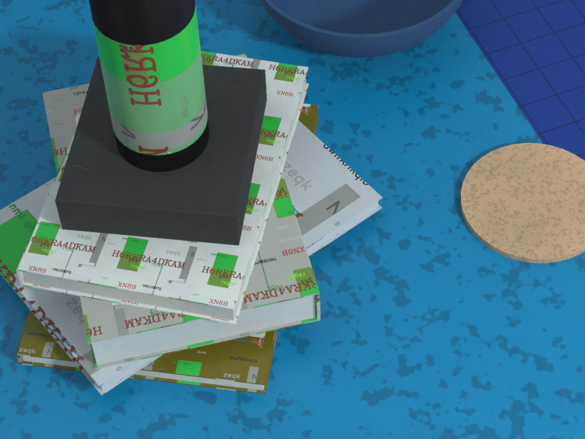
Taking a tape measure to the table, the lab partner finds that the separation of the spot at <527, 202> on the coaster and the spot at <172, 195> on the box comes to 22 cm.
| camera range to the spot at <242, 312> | 73.4 cm |
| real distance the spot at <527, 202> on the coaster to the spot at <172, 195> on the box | 22 cm |
